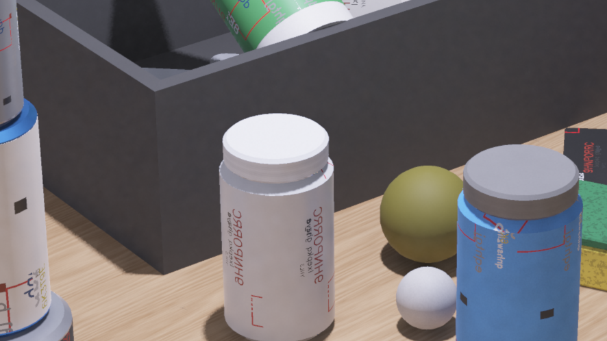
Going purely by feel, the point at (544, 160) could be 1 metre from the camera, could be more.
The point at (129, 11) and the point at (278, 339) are 0.4 metres apart.
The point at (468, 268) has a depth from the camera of 1.3 metres.
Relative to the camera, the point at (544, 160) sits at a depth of 1.3 metres.
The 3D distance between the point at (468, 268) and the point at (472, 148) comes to 0.3 metres.
